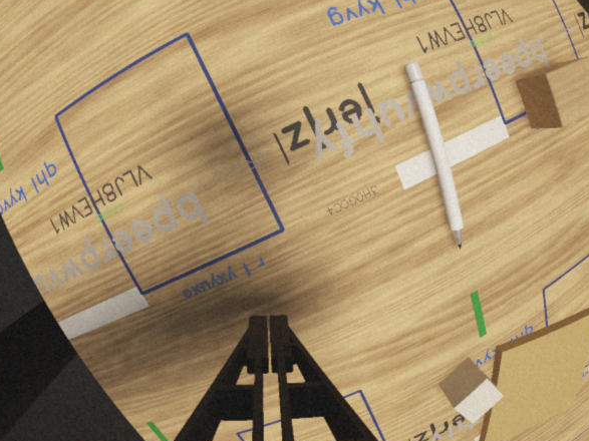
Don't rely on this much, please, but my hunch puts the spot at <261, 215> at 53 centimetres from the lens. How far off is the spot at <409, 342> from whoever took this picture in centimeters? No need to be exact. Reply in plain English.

Along the camera's viewing axis, the spot at <409, 342> is 19 centimetres out.

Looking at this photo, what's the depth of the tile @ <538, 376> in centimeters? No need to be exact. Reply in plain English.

The tile @ <538, 376> sits 20 centimetres from the camera.

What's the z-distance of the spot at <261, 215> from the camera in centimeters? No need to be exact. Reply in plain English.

In camera coordinates, the spot at <261, 215> has a depth of 17 centimetres.

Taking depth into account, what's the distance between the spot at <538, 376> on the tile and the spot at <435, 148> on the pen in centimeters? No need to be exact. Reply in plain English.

The direct distance between the spot at <538, 376> on the tile and the spot at <435, 148> on the pen works out to 19 centimetres.

